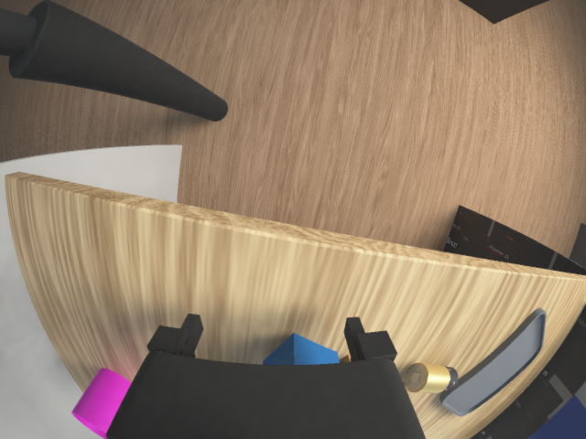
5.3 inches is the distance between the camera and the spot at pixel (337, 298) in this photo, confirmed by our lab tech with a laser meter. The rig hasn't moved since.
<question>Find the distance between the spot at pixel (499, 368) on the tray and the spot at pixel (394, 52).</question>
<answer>32.6 inches</answer>
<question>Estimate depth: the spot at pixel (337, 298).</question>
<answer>5.3 inches</answer>
